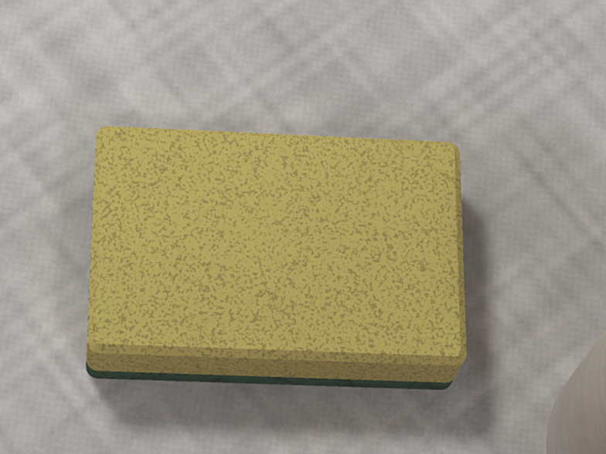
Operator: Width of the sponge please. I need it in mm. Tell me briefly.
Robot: Maybe 70 mm.
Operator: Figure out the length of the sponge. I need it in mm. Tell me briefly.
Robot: around 103 mm
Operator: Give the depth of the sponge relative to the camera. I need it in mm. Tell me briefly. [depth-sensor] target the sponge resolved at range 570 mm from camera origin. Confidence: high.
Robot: 570 mm, as you mentioned.
